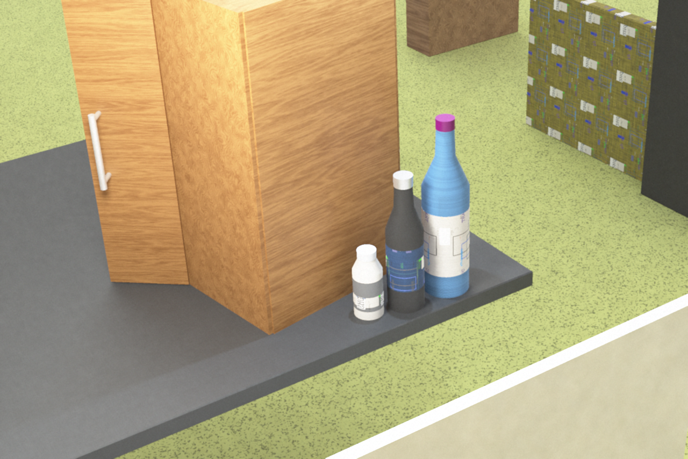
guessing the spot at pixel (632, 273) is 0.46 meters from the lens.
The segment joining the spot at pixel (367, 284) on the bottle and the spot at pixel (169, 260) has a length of 0.35 meters.
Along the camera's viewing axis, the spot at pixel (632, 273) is 3.11 meters out.
